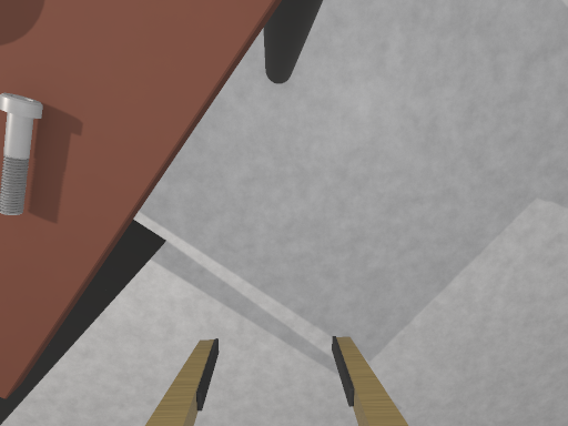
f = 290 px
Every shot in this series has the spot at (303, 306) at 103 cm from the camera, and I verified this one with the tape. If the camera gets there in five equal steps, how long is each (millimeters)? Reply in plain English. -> That would be 206 mm.
